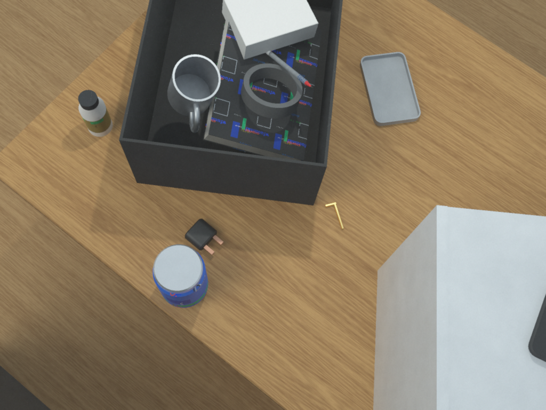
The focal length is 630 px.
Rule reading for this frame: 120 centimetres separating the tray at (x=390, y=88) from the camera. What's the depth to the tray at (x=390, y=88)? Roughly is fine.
120 centimetres
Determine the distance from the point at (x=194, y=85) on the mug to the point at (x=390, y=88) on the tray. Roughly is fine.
38 centimetres
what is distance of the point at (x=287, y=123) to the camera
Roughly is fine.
107 centimetres
